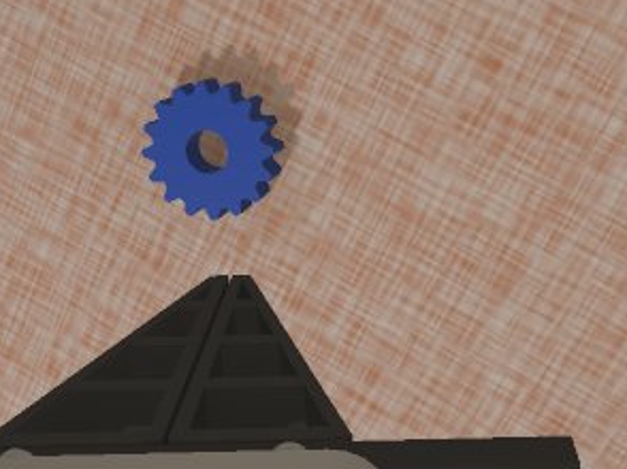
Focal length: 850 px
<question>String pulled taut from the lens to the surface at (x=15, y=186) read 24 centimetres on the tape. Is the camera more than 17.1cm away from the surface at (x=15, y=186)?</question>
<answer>Yes.</answer>
